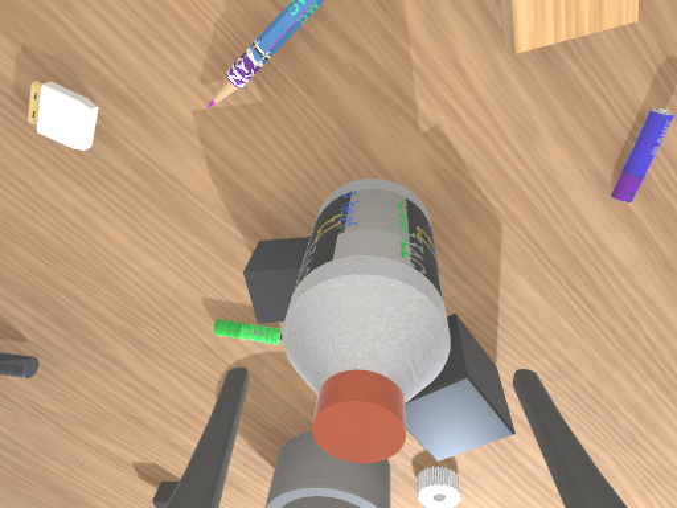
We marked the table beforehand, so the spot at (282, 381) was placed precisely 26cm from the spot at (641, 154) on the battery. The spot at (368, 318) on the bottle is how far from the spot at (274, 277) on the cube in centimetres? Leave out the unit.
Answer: 9.7
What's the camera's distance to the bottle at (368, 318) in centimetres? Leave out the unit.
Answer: 15.7
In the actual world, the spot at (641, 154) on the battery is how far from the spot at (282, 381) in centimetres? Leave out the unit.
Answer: 26
